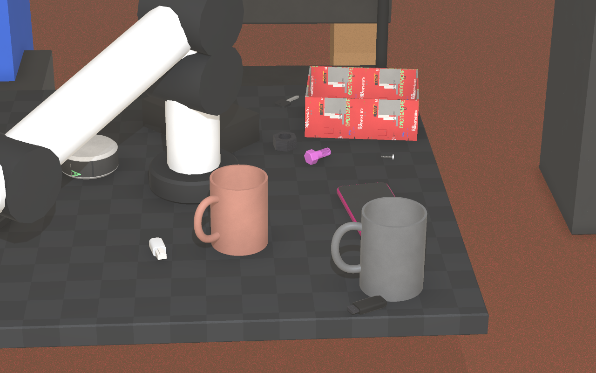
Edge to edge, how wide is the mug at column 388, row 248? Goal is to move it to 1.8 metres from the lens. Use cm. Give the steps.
Distance from the camera ≈ 169.6 cm
Edges: (331, 245), (424, 250)
Size in pixels = √((424 − 331)² + (250 − 245)²) = 93 px
Focal length ≈ 1390 px
Actual size = distance from the camera × size in pixels / focal length = 169.6 × 93 / 1390 = 11.3 cm
